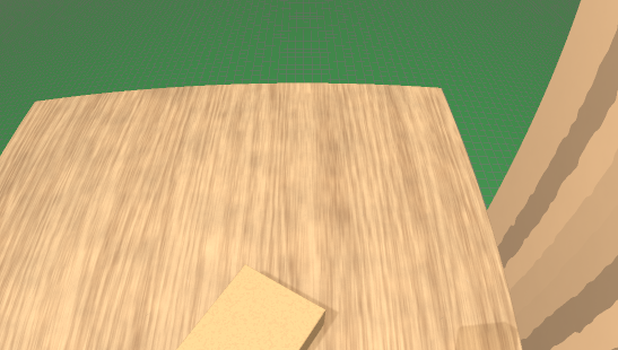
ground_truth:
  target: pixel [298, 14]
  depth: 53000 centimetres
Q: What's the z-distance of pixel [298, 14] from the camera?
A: It looks closer to 231.1 centimetres, so I'd double-check that 53000 centimetres.
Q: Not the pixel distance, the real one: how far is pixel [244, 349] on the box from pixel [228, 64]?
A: 176.7 centimetres
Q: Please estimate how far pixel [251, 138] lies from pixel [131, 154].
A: 17.7 centimetres
